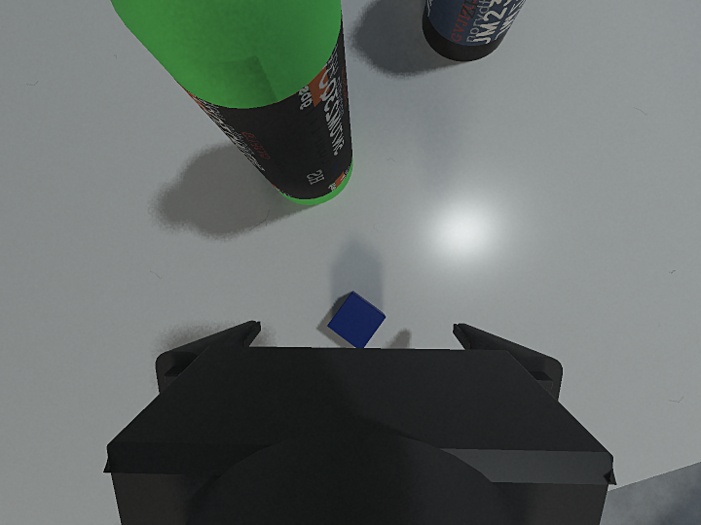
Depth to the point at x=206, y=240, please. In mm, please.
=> 218 mm, roughly.
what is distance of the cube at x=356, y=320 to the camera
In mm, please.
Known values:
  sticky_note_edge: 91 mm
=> Roughly 182 mm from the viewpoint.
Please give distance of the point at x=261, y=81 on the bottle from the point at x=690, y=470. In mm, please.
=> Close to 1683 mm.
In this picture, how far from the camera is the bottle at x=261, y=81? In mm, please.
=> Its depth is about 85 mm.
